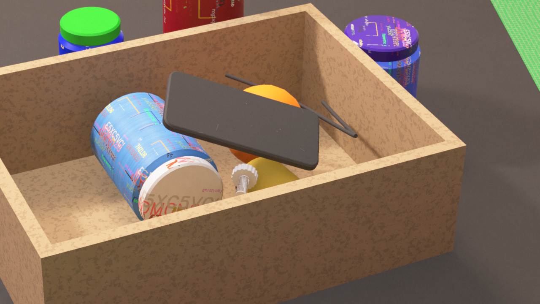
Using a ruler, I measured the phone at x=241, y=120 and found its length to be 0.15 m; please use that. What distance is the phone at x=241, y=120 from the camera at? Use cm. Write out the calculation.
True size = 15.0 cm (as stated)
Edges: (165, 98), (318, 142)
Size in pixels = sqrt((318 - 165)^2 + (142 - 98)^2) = 159 px
Focal length ≈ 1380 px
Distance from the camera = focal length * true size / size in pixels = 1380 * 15.0 / 159 = 130.2 cm
